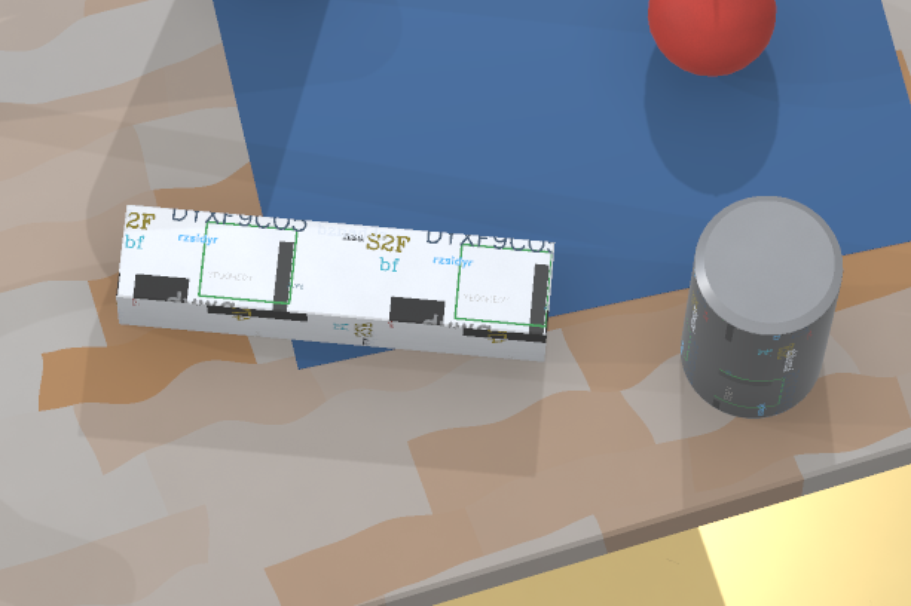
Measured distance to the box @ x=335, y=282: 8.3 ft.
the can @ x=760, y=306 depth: 8 ft
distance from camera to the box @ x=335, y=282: 8.3 ft
